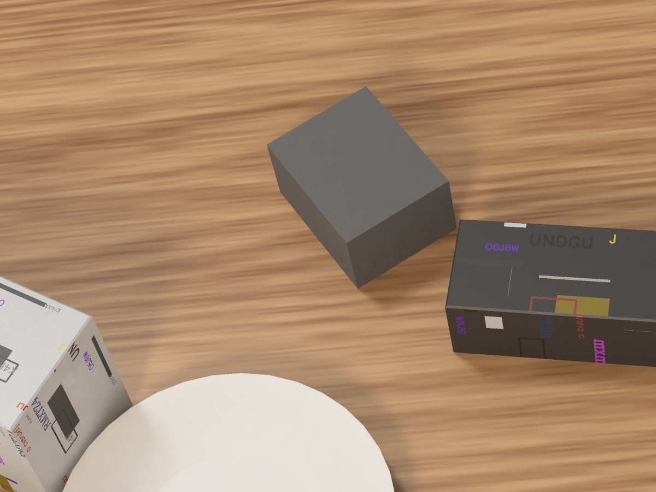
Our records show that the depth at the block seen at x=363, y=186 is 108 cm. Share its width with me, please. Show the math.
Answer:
Distance ≈ 108.0 cm, as given
Endpoints: (309, 227), (415, 143)
Size in the image = √((415 − 309)² + (227 − 143)²) = 135 px
Focal length ≈ 2020 px
Actual size = distance × size in the image / focal length = 108.0 × 135 / 2020 = 7.2 cm
